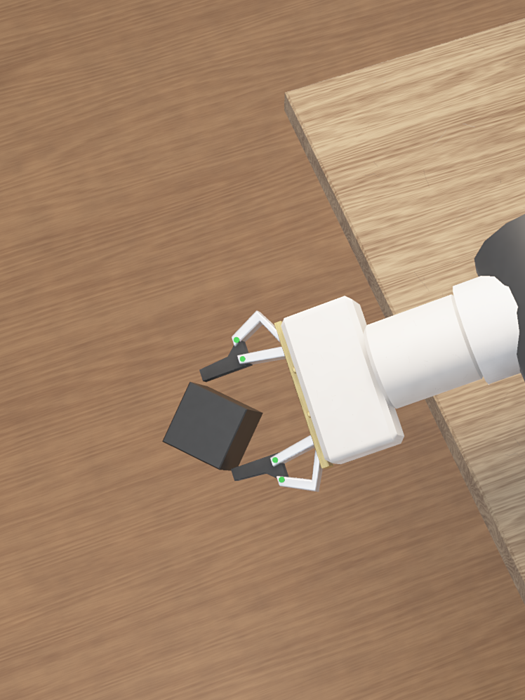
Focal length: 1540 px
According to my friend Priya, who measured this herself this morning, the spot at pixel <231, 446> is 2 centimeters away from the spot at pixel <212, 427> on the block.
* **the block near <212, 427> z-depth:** 112.8 centimeters
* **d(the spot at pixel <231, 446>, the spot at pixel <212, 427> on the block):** 2 centimeters
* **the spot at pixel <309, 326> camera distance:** 112.1 centimeters
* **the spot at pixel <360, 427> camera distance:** 110.5 centimeters
